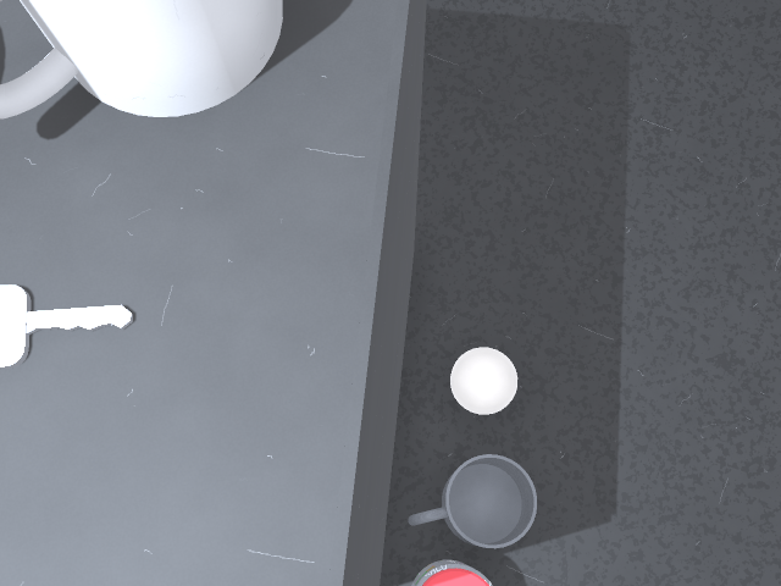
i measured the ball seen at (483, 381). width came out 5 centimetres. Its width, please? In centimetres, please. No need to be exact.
5 centimetres
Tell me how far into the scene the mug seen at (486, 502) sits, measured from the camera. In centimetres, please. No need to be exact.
65 centimetres
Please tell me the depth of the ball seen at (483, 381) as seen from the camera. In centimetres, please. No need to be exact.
62 centimetres
